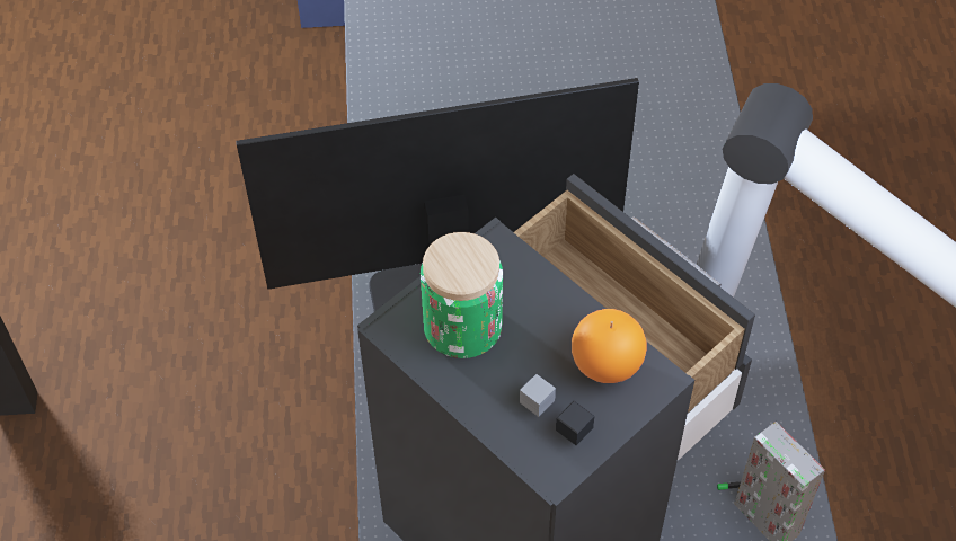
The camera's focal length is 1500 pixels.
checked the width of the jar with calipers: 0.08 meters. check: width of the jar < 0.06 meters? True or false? False.
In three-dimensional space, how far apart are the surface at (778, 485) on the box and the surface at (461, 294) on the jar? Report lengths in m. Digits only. 0.59
